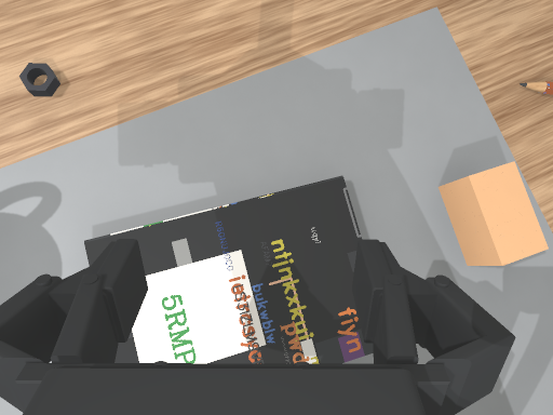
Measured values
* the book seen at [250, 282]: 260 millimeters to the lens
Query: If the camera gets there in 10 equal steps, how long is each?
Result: 26 millimeters
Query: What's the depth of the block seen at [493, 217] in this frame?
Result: 266 millimeters
